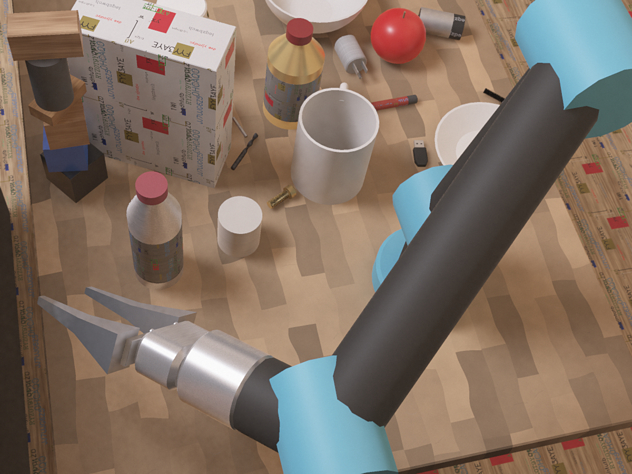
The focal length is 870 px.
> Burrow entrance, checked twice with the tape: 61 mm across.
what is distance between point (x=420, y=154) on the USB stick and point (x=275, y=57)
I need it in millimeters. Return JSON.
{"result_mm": 217}
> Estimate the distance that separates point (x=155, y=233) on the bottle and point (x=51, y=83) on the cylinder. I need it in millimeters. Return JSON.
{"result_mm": 174}
